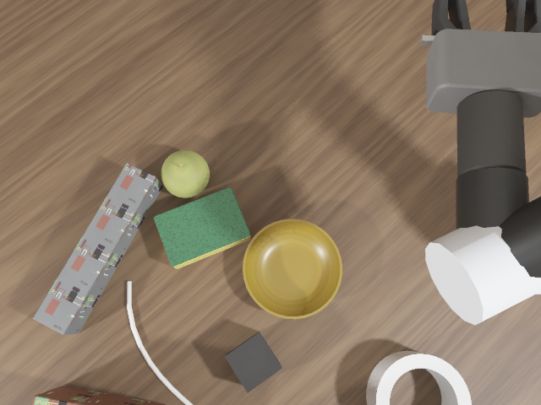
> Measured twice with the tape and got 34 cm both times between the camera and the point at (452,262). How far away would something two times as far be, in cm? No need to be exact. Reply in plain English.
That would be 68 cm.
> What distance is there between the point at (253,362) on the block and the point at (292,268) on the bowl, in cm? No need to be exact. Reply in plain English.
As the crow flies, the point at (253,362) on the block to the point at (292,268) on the bowl is 12 cm.
